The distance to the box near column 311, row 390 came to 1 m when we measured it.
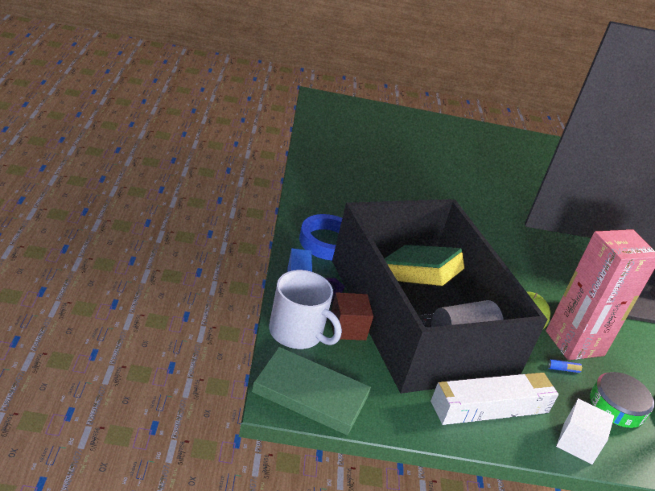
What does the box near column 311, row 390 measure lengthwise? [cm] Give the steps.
Depth ≈ 100.0 cm (your figure)
Edges: (264, 368), (360, 411)
Apparent span = √((360 - 264)² + (411 - 368)²) = 105 px
Focal length ≈ 770 px
Physical span = depth × apparent span / focal length = 100.0 × 105 / 770 = 13.6 cm
